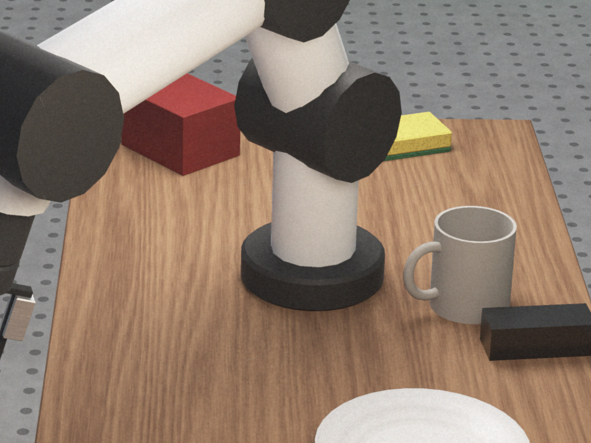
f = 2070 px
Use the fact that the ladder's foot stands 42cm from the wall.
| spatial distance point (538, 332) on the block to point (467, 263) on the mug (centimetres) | 10 |
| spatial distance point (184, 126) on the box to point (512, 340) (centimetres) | 50 |
